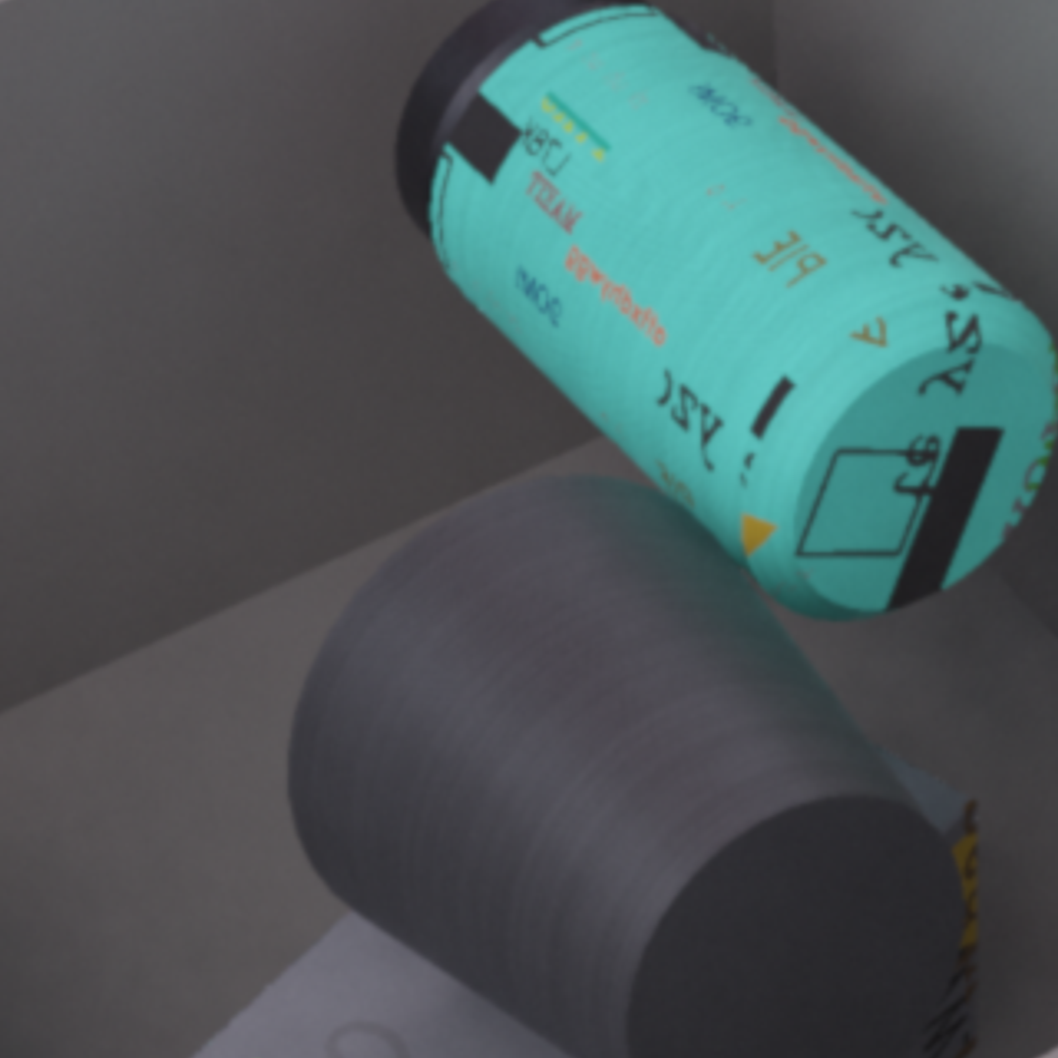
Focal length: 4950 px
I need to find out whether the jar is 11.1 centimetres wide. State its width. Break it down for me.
Depth ≈ 83.3 cm
Opposite edges: (593, 422), (850, 160)
Size in pixels = √((850 − 593)² + (422 − 160)²) = 367 px
Actual size = depth × size in pixels ÷ focal length = 83.3 × 367 ÷ 4950 = 6.2 cm
